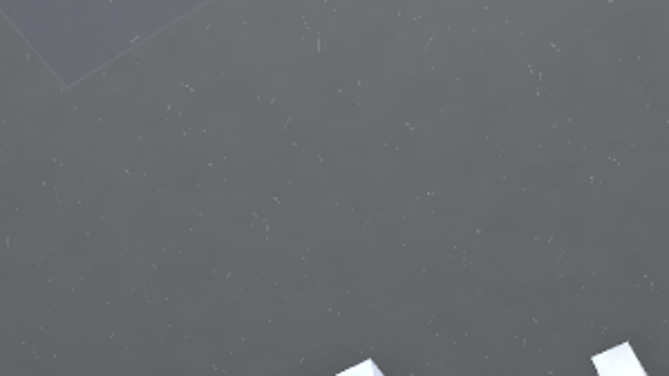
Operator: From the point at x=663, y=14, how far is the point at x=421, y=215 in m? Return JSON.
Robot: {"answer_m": 0.454}
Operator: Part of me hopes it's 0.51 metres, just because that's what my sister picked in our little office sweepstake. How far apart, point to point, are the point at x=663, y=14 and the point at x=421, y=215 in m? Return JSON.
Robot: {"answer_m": 0.454}
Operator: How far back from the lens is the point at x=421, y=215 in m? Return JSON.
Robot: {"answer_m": 1.586}
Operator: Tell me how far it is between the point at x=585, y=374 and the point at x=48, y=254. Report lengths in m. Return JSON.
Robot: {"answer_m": 0.957}
